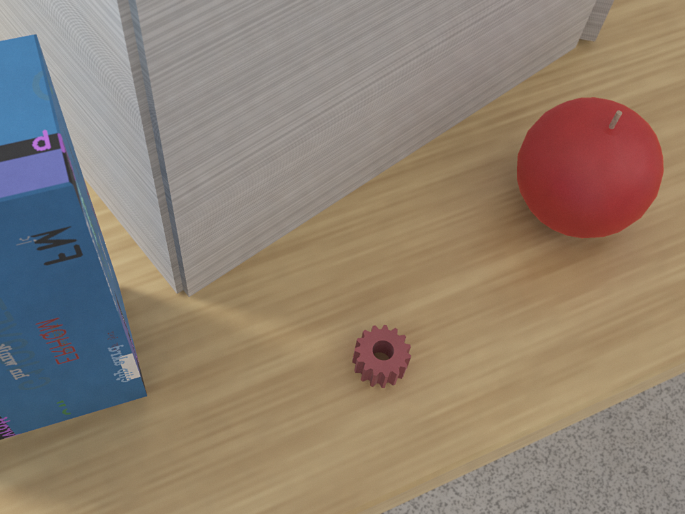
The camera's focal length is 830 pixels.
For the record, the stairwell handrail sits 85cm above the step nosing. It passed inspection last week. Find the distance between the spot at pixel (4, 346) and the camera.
Measured from the camera, the spot at pixel (4, 346) is 28.8cm away.

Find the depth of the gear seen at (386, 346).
Along the camera's viewing axis, the gear seen at (386, 346) is 38cm out.

